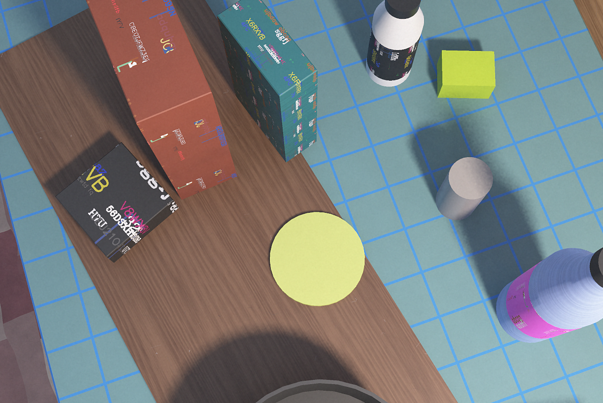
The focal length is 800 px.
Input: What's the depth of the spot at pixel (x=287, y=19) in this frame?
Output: 82.3 centimeters
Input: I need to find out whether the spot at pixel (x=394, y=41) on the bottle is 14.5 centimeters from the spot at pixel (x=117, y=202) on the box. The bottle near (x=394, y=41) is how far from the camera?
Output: 70.8 centimeters
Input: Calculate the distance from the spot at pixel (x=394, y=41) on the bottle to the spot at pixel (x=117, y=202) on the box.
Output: 29.2 centimeters
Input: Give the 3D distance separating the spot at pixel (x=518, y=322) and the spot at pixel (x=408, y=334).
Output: 10.4 centimeters
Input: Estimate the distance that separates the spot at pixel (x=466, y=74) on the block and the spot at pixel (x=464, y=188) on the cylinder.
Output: 13.6 centimeters
